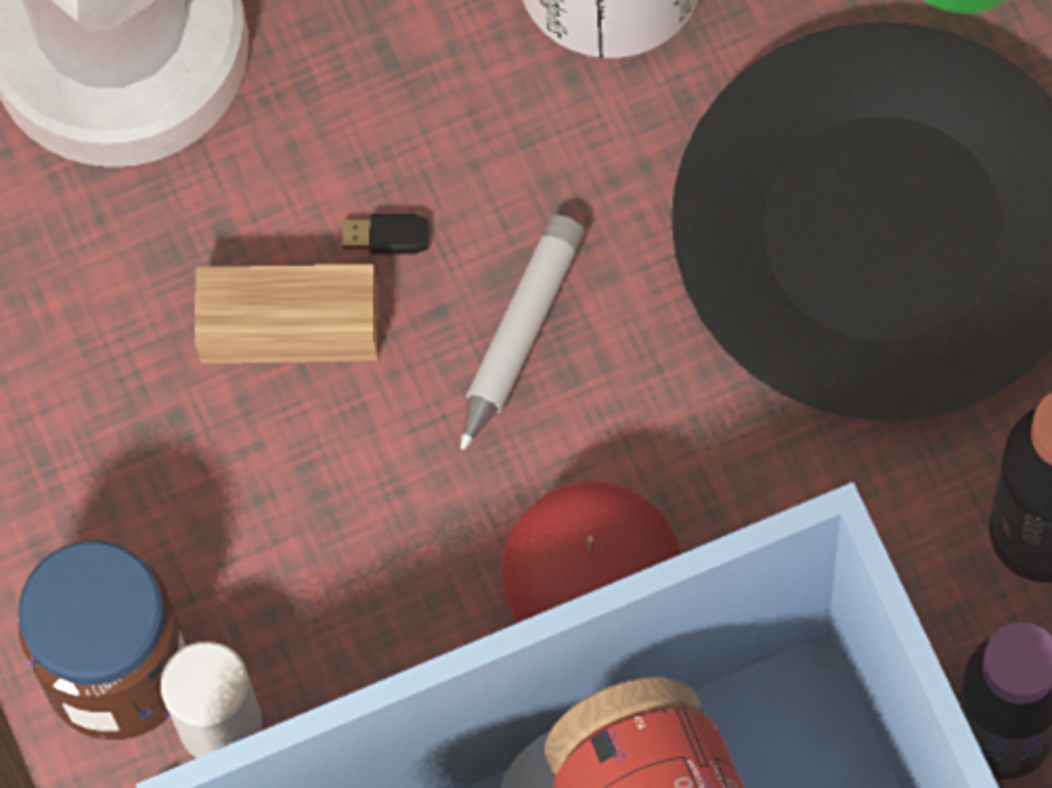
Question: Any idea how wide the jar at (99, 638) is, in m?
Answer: 0.06

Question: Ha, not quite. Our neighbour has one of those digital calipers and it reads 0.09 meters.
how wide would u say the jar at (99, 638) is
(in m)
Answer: 0.09

